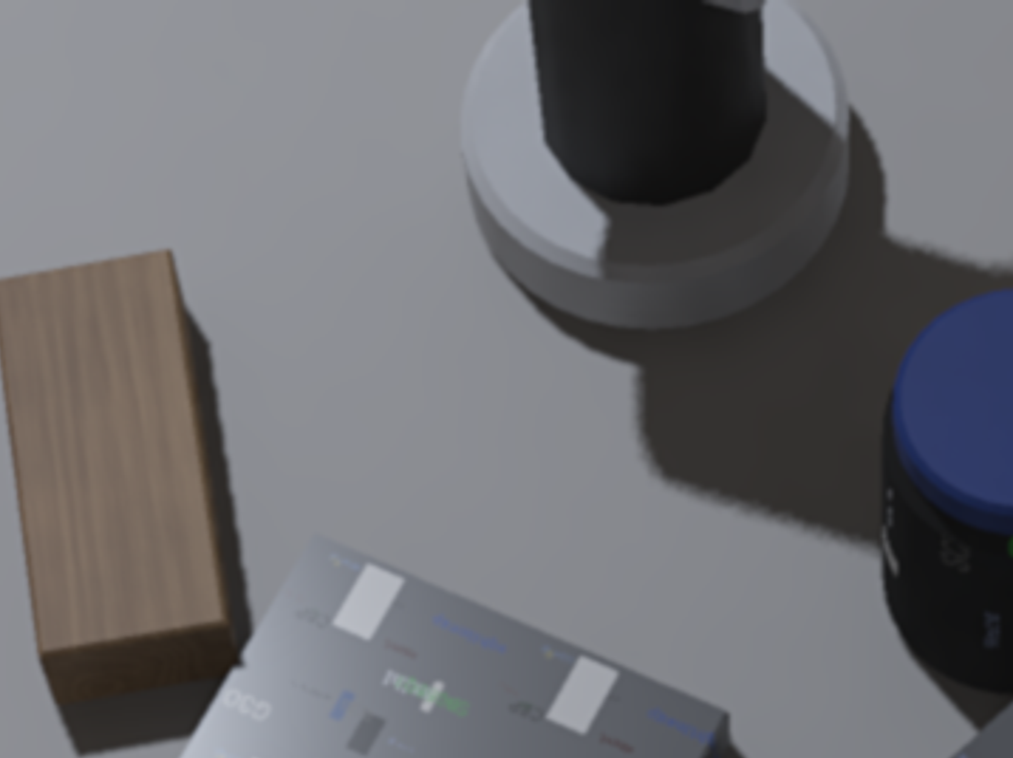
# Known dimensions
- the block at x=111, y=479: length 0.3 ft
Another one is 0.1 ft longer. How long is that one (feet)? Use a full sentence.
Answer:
That comes to 0.4 ft.
